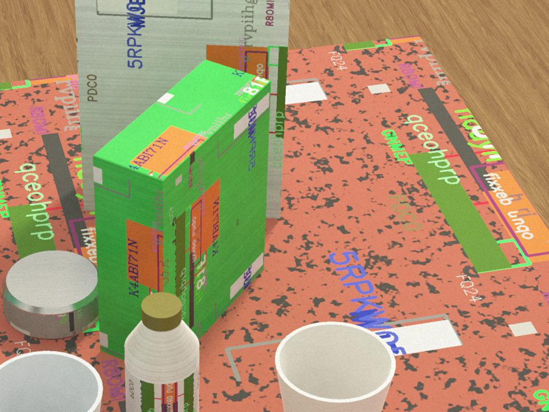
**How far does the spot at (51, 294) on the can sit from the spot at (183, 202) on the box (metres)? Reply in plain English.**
About 0.17 meters, straight-line.

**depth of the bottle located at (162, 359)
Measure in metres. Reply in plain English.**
I'd say 1.23 meters.

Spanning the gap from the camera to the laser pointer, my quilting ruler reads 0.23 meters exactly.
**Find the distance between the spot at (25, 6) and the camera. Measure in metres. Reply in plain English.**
Roughly 3.59 meters.

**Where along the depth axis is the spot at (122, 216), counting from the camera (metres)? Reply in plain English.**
Approximately 1.28 meters.

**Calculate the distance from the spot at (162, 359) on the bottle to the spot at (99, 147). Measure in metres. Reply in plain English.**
roughly 0.32 meters

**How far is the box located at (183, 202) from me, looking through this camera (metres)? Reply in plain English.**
Somewhere near 1.28 meters.

